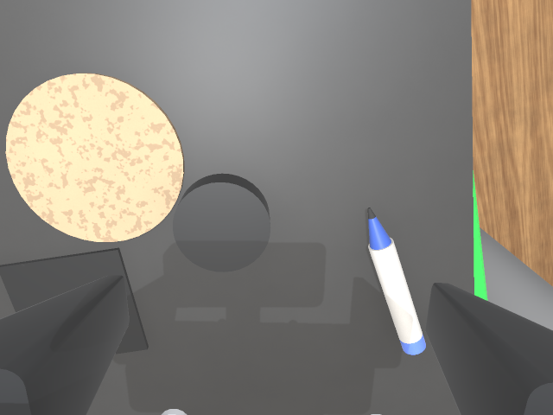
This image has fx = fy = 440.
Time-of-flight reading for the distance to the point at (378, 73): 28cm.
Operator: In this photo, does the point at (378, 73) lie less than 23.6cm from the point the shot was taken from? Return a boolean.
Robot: False
